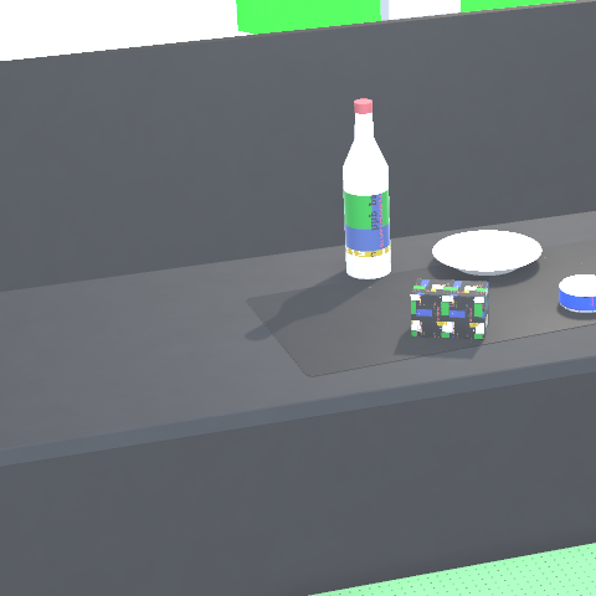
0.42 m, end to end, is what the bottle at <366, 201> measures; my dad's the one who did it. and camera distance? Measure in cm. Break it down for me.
Real size ≈ 42.0 cm (from the question)
Endpoints: (363, 99), (368, 278)
Size in pixels = √((368 − 363)² + (278 − 99)²) = 179 px
Focal length ≈ 1960 px
Distance from the camera = focal length × real size ÷ size in pixels = 1960 × 42.0 ÷ 179 = 459.9 cm
